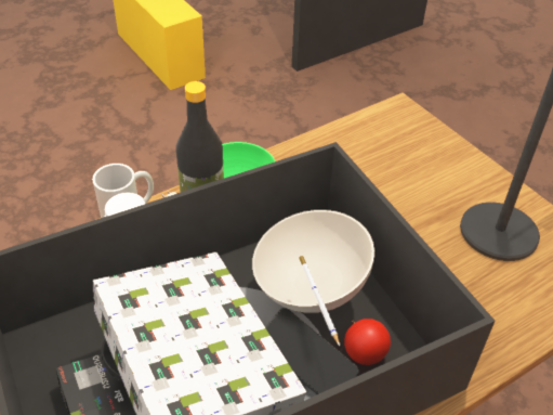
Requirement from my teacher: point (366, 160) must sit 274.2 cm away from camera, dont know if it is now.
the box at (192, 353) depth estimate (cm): 86.4
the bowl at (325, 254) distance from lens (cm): 110.7
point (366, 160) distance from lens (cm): 136.7
